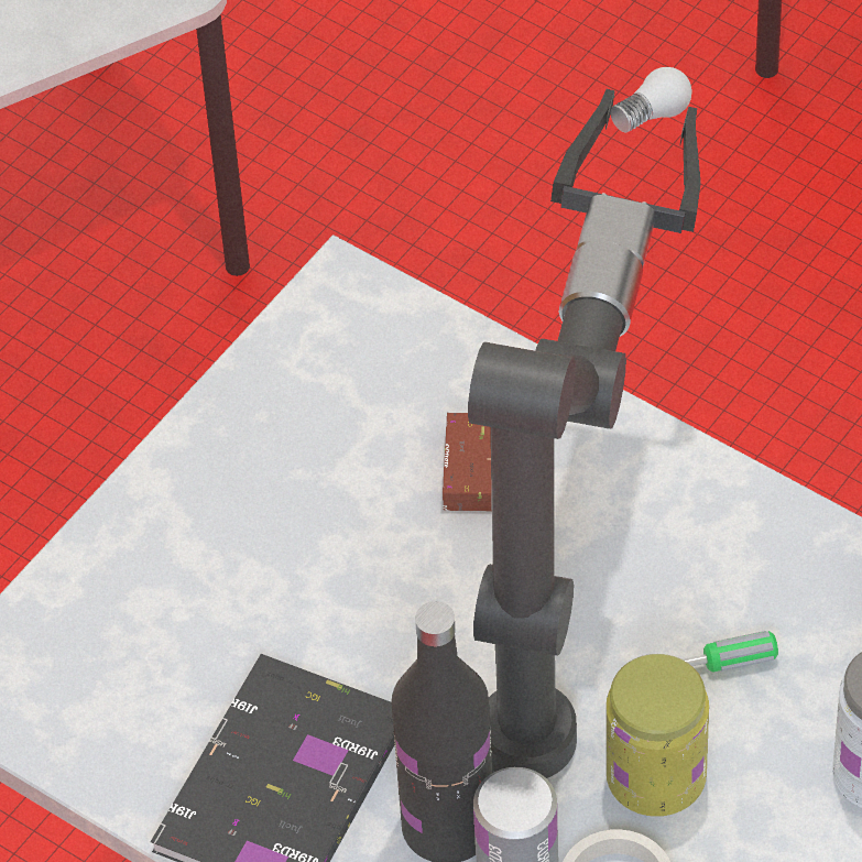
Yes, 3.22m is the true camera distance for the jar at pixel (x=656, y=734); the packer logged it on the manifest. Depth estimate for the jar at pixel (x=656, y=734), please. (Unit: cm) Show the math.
Depth ~ 322.0 cm, as given
So the depth is 322.0 cm.
